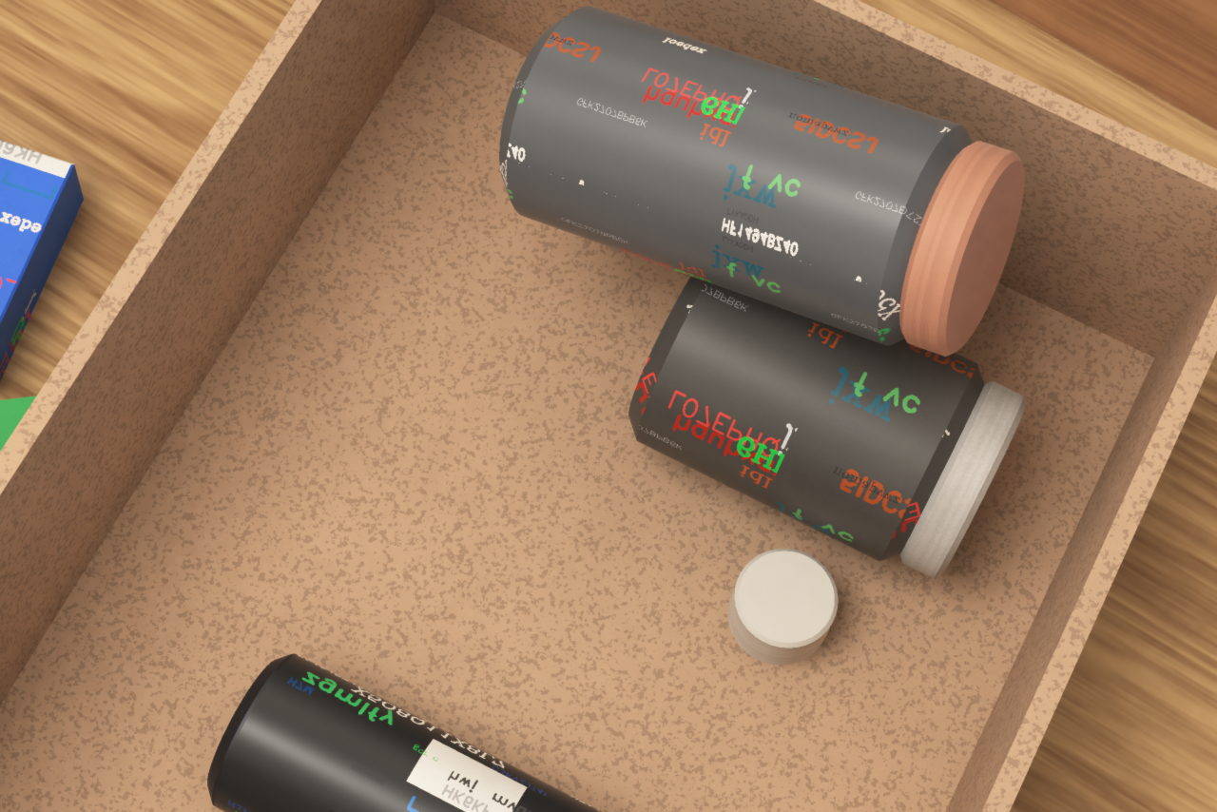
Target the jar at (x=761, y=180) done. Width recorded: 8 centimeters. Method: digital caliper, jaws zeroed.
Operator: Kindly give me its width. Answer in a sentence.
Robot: The true width of the jar at (x=761, y=180) is 8 centimeters.
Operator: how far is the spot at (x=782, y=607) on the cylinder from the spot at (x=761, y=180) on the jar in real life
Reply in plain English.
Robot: Straight-line distance, the spot at (x=761, y=180) on the jar to the spot at (x=782, y=607) on the cylinder: 17 centimeters.
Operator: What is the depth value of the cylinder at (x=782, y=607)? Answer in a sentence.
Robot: The cylinder at (x=782, y=607) sits 96 centimeters from the camera.
